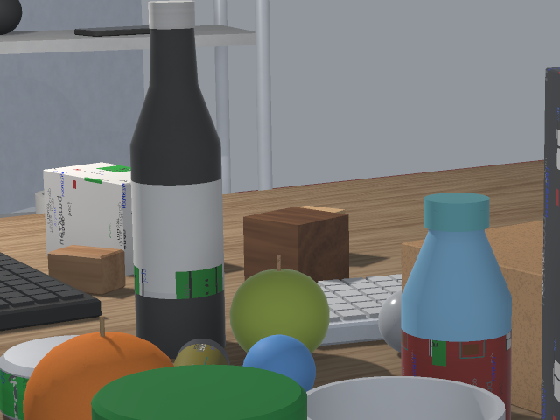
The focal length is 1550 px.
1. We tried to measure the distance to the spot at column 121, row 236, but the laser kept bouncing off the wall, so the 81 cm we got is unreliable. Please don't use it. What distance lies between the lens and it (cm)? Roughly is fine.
126 cm.
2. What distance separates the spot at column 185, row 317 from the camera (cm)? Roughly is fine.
101 cm.
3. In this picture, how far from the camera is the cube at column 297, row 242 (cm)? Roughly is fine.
117 cm.
